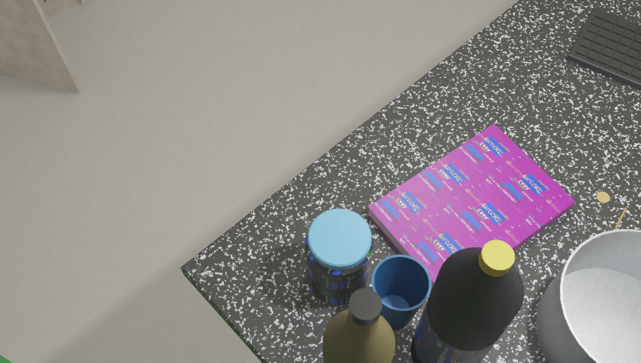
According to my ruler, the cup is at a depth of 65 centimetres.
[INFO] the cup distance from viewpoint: 65 centimetres
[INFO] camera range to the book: 70 centimetres
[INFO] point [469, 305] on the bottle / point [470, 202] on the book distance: 24.5 centimetres
